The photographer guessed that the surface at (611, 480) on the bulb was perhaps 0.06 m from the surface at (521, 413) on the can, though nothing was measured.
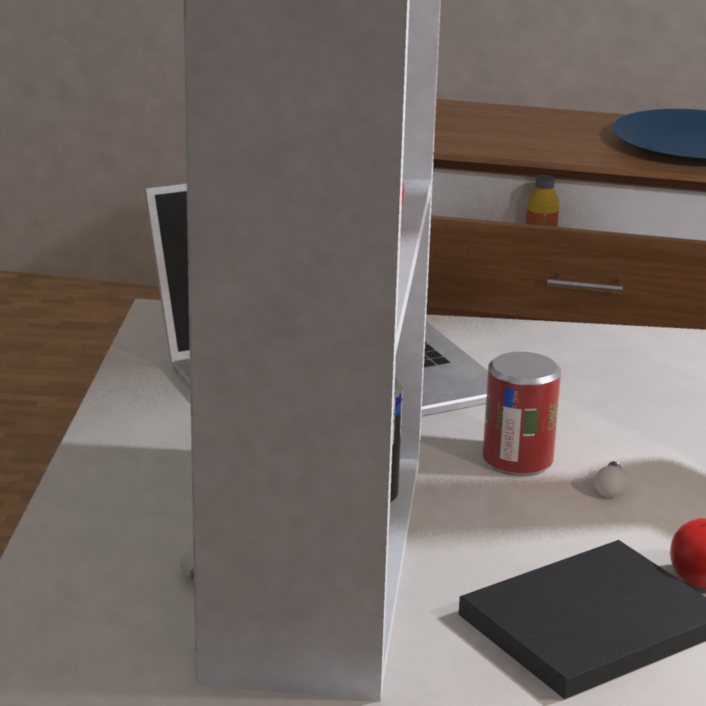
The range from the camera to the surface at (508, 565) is 1.55 m.
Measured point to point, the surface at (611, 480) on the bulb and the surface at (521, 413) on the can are 0.11 m apart.
